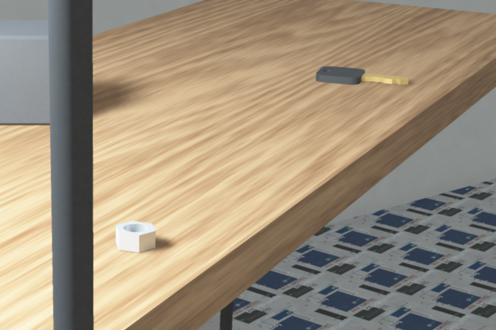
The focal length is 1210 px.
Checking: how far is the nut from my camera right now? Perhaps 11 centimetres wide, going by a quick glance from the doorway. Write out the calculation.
Actual size ≈ 1.0 cm
Edges: (116, 236), (155, 236)
Apparent size = 155 - 116 = 39 px
Depth = focal length · actual size / apparent size = 1210 · 1.0 / 39 = 31.0 cm
